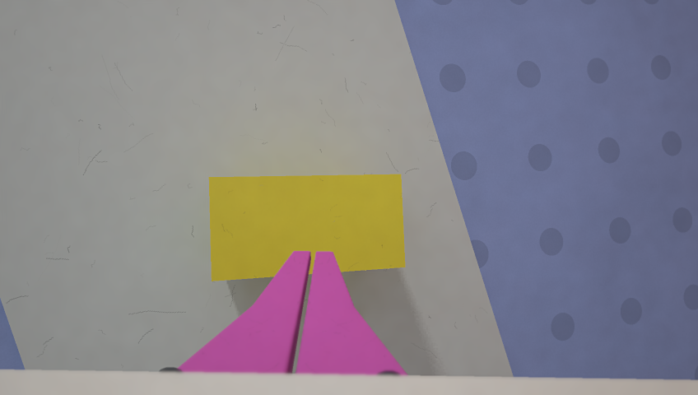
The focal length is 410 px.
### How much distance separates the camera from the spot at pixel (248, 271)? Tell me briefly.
Roughly 0.151m from the viewpoint.

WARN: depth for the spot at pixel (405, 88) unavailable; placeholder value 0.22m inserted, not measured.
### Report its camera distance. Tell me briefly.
0.223m from the camera.

